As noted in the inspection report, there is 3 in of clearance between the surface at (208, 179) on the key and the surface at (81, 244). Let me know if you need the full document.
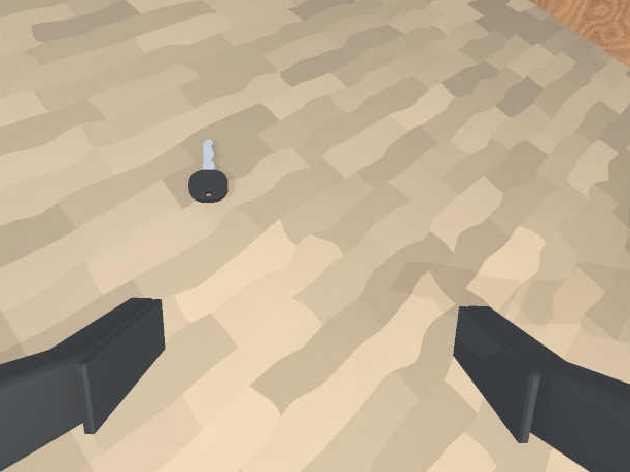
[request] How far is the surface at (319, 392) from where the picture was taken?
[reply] 6 in.
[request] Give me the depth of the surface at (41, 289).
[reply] 6 in.
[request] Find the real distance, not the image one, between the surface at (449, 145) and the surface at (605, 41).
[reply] 12 in.
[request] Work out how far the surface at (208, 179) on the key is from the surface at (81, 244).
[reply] 3 in.
